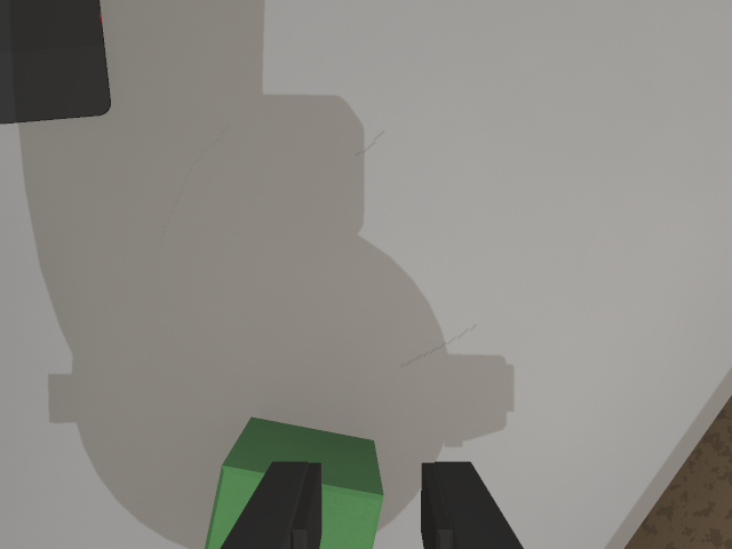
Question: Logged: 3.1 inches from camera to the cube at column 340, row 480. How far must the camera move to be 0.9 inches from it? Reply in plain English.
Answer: That comes to 2.2 inches.

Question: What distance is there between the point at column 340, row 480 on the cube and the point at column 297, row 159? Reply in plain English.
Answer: Straight line: 2.4 inches.

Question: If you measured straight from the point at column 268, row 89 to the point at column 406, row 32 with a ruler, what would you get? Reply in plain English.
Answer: It comes to 1.2 inches.

